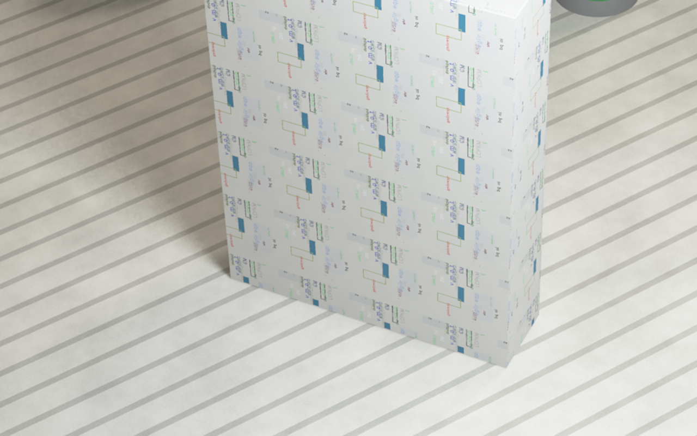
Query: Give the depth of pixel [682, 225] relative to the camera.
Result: 1.43 m
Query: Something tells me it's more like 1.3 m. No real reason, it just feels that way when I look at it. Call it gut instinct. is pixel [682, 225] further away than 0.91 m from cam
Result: yes
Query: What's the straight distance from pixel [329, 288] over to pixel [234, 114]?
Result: 0.14 m
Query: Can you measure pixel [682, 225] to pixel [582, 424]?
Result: 0.2 m
